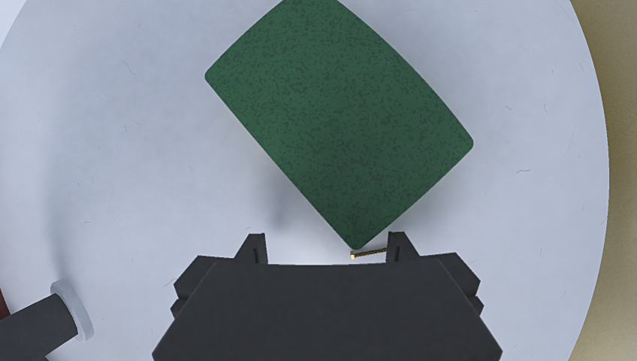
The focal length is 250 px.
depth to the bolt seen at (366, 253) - 0.127 metres.
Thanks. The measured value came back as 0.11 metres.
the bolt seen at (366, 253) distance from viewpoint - 0.11 metres.
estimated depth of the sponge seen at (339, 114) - 0.088 metres.
